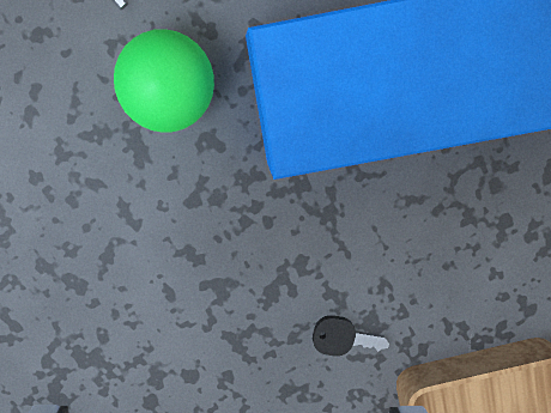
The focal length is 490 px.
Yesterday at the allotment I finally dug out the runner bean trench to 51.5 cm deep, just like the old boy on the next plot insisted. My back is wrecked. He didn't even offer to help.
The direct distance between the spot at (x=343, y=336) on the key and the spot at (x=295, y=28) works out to 15.2 cm.
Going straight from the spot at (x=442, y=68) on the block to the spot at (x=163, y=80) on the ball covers 10.2 cm.
